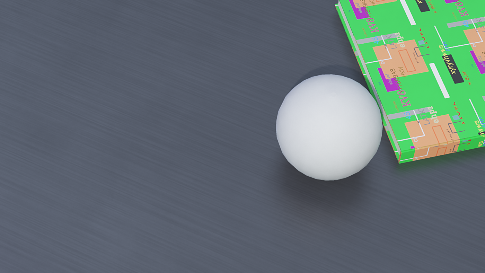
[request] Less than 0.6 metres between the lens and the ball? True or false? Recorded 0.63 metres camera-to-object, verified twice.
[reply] False
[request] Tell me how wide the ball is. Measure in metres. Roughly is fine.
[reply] 0.07 metres
